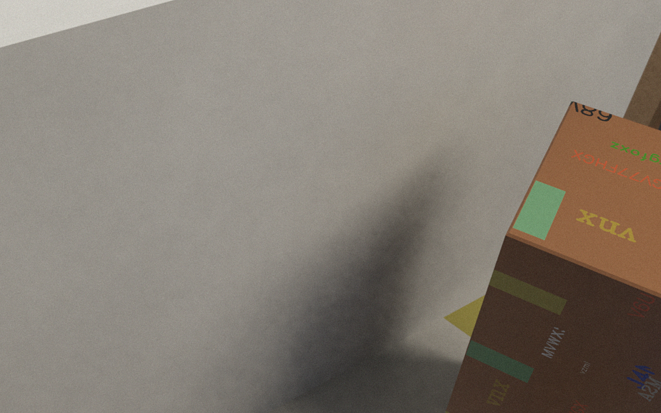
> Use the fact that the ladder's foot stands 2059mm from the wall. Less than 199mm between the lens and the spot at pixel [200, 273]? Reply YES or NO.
NO.
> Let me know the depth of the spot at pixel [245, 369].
341mm.
